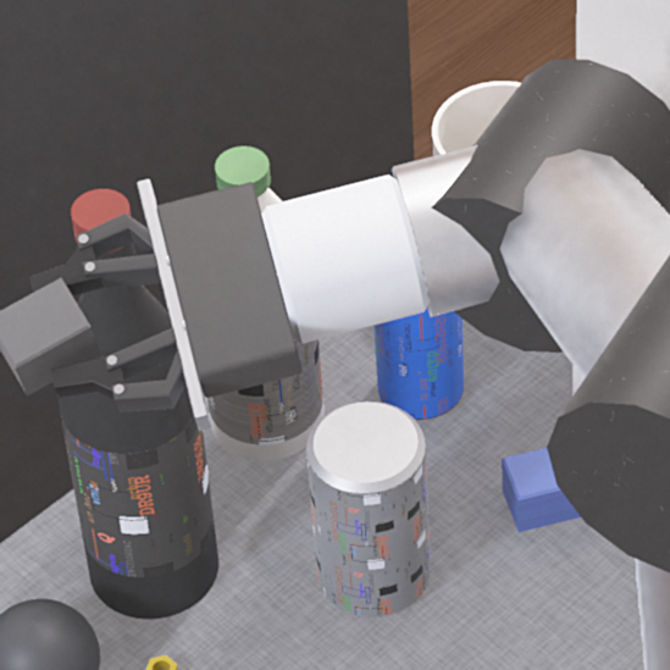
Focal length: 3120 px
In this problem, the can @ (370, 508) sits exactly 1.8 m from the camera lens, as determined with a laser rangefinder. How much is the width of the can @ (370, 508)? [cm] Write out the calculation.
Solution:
Distance from the camera ~ 180.0 cm (your figure)
Endpoints: (313, 512), (428, 506)
Span in the image = sqrt((428 - 313)**2 + (512 - 506)**2) = 115 px
True span = distance from the camera * span in the image / focal length = 180.0 * 115 / 3120 = 6.6 cm
